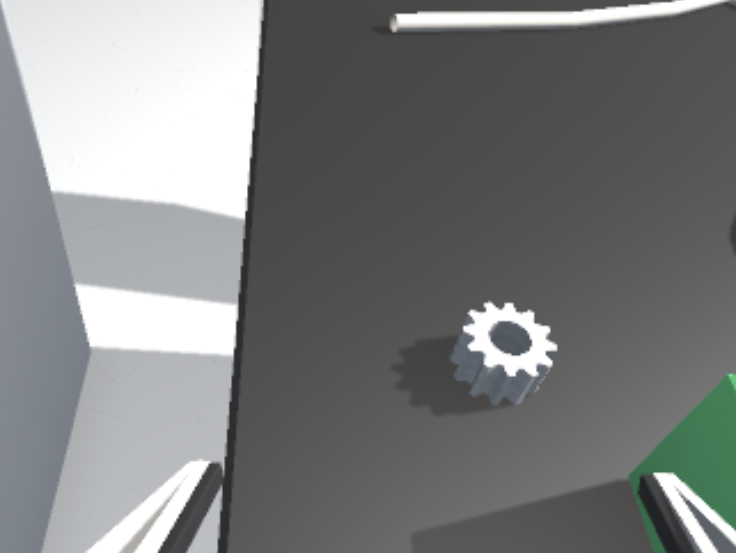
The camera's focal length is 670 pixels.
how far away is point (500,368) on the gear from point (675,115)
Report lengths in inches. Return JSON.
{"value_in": 7.1}
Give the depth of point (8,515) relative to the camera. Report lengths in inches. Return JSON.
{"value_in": 23.2}
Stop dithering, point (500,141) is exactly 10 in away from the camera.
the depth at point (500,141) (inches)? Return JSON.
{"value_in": 10}
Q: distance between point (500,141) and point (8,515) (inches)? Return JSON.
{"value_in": 23.2}
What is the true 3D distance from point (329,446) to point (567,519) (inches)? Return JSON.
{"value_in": 2.3}
